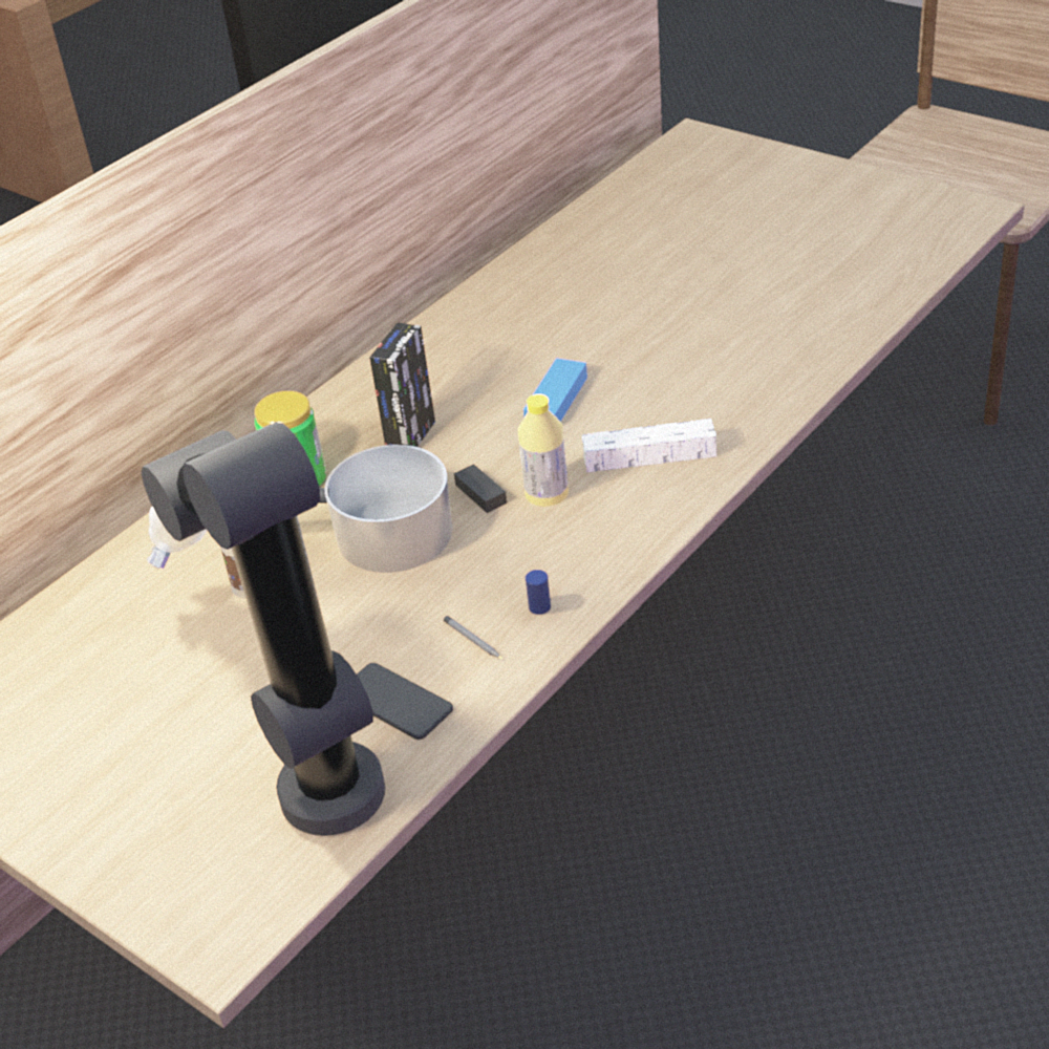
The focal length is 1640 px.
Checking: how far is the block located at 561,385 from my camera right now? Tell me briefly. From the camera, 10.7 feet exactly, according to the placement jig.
It's 10.7 feet.
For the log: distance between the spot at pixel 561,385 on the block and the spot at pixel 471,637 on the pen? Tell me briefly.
Straight line: 2.3 feet.
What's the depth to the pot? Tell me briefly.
10.1 feet from the camera.
